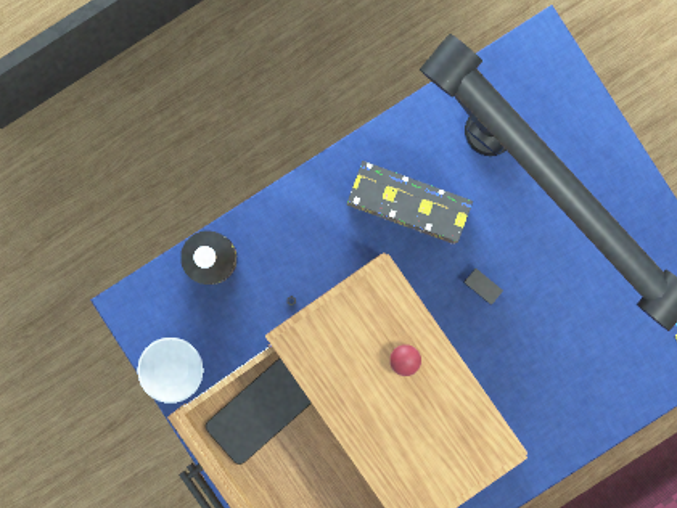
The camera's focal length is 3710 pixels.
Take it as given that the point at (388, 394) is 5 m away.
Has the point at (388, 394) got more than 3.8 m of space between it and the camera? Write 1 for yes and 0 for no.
1
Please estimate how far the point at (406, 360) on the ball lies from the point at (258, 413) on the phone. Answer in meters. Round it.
0.3 m
